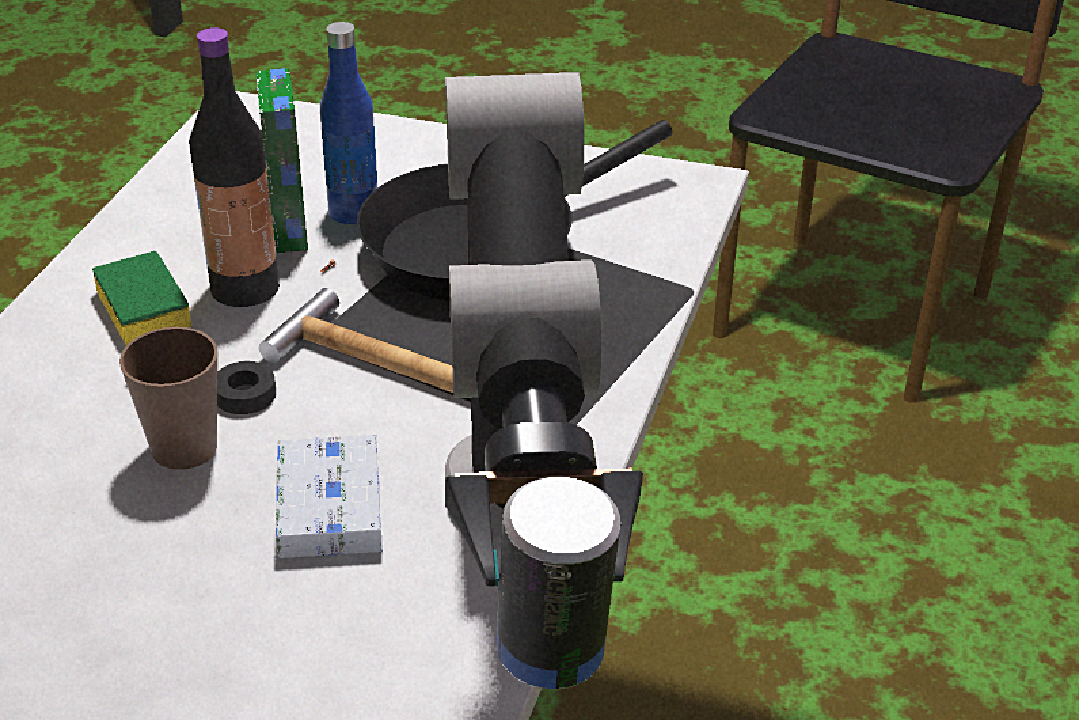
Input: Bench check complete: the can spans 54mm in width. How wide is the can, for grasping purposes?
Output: Based on your figure, 54mm.
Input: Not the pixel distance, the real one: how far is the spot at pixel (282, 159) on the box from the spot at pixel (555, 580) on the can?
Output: 823mm
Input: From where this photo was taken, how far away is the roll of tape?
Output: The camera is 1351mm from the roll of tape.
